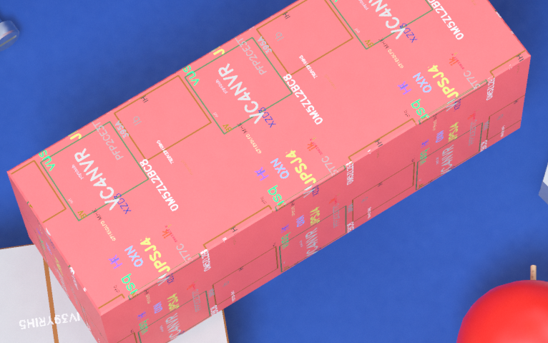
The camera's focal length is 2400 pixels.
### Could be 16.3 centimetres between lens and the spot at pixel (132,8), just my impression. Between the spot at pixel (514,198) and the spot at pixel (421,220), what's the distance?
4.4 centimetres

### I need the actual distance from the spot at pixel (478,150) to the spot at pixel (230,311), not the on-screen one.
14.1 centimetres

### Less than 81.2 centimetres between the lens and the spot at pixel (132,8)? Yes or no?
no

